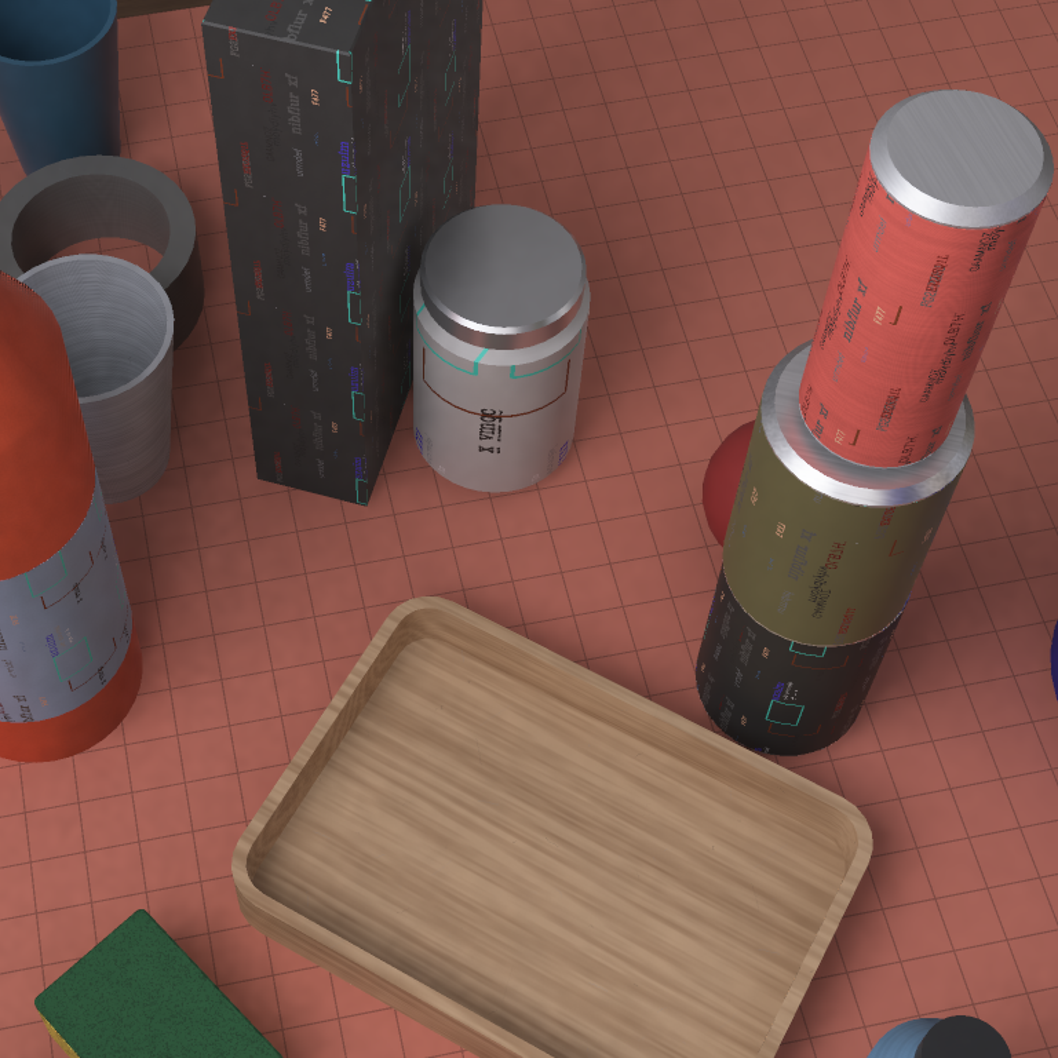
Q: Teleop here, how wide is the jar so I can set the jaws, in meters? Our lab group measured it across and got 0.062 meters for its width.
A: 0.062
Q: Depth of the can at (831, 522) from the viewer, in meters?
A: 0.582
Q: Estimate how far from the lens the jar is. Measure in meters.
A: 0.705
